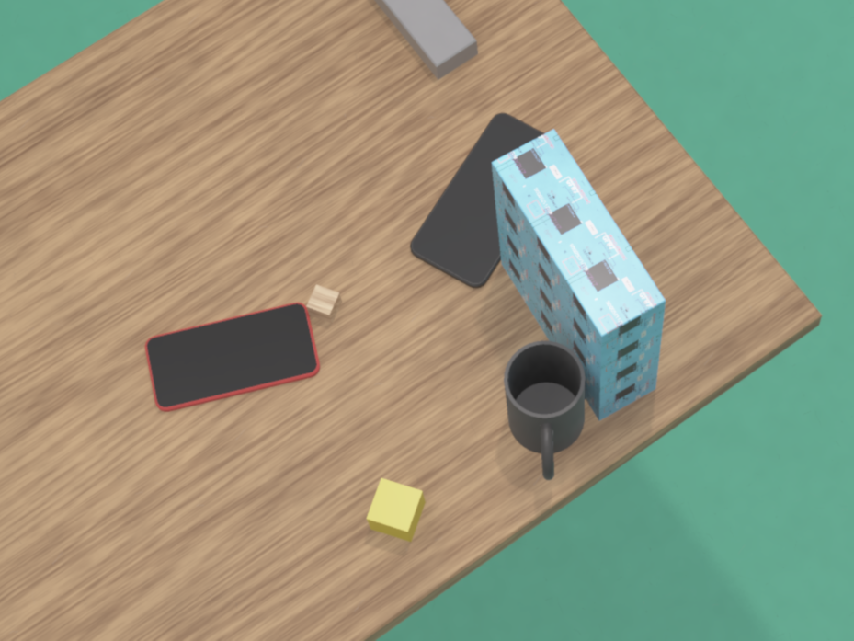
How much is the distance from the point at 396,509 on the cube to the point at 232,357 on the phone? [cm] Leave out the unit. 21
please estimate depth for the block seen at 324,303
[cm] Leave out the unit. 173
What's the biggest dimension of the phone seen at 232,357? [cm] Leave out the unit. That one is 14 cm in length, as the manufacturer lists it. 14
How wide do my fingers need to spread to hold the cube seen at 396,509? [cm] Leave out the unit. 4
